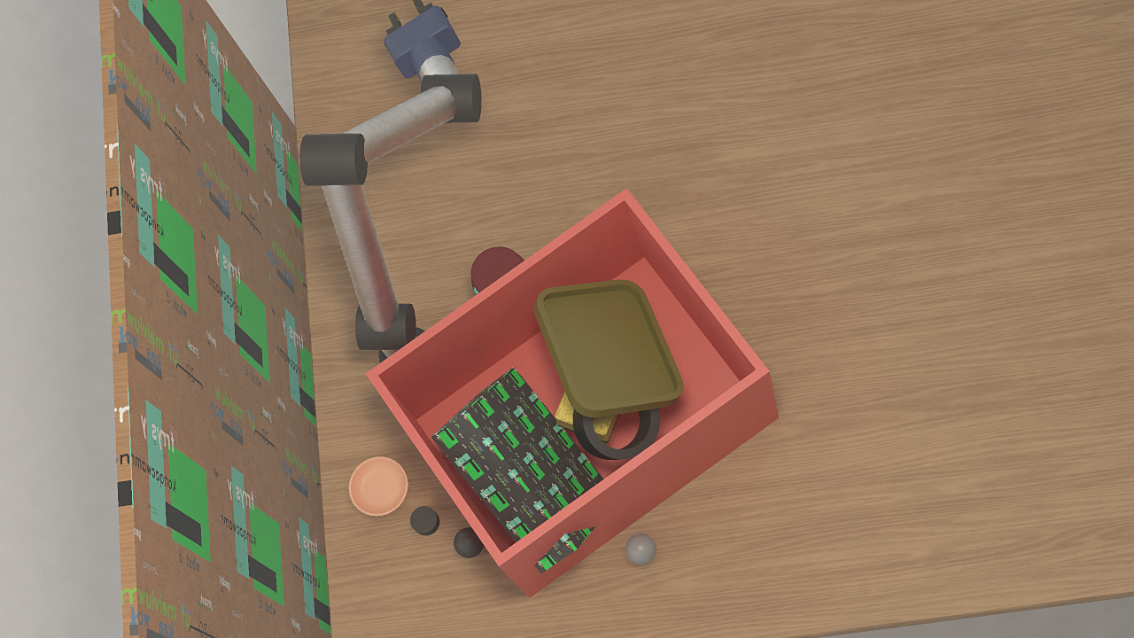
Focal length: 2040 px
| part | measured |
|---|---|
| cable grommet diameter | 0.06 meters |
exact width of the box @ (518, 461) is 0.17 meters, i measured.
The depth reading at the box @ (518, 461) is 2.46 meters.
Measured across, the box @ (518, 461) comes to 0.17 meters.
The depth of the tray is 2.51 meters.
